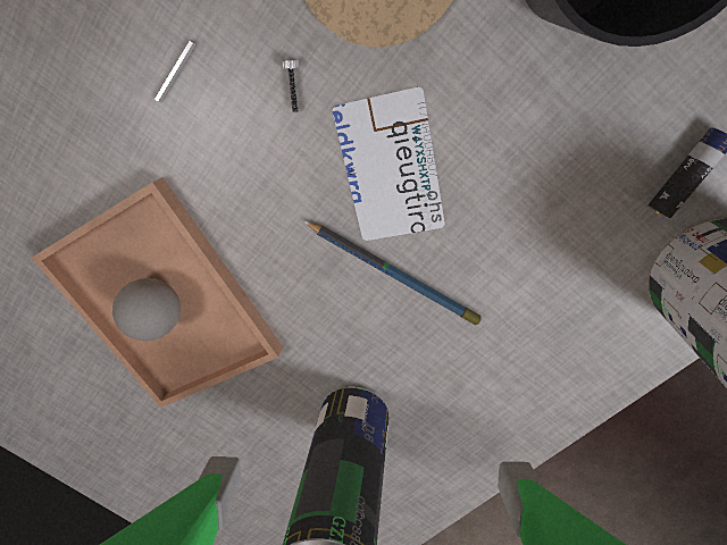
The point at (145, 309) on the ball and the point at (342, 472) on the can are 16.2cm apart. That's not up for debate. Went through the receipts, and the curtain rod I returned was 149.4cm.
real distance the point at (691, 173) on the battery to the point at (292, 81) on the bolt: 22.8cm
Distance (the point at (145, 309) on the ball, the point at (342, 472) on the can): 16.2cm
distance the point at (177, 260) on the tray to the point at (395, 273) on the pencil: 15.3cm
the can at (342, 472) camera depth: 29.1cm
